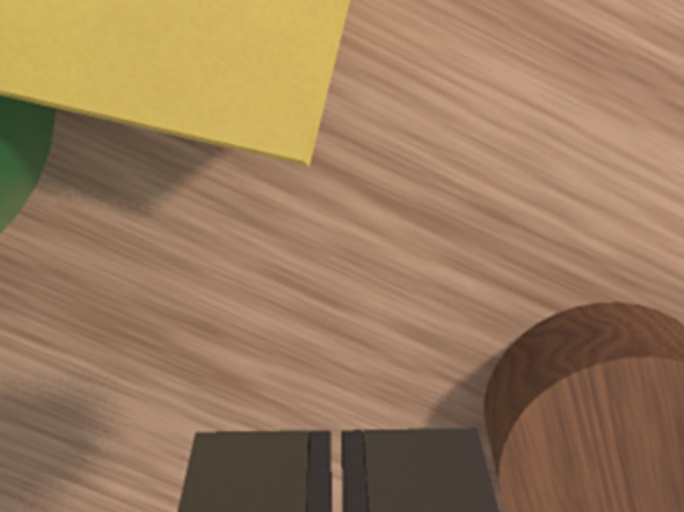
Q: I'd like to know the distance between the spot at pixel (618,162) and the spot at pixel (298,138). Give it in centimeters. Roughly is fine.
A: approx 8 centimetres
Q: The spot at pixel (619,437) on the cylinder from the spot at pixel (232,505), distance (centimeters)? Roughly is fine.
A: Somewhere around 12 centimetres.
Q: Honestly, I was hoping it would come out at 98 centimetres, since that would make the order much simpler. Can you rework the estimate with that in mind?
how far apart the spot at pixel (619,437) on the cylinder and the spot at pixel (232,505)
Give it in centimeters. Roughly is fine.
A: Close to 12 centimetres.
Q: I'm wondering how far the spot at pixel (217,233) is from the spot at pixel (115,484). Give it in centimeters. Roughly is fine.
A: About 7 centimetres, straight-line.
